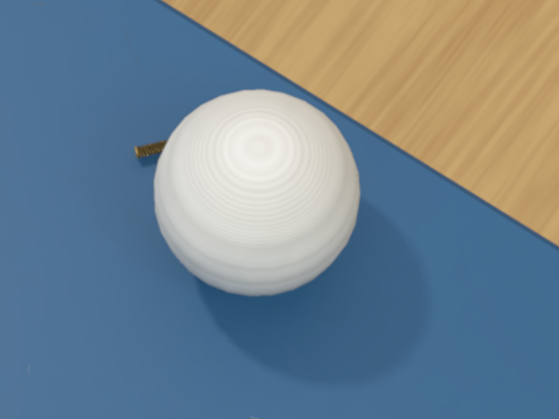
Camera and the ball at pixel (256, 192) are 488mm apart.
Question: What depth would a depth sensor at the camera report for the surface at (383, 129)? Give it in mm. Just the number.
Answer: 1364

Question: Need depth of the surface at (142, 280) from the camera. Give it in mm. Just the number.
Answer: 520

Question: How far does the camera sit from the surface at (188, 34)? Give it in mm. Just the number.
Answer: 543

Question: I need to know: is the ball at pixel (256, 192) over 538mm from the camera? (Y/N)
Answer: N

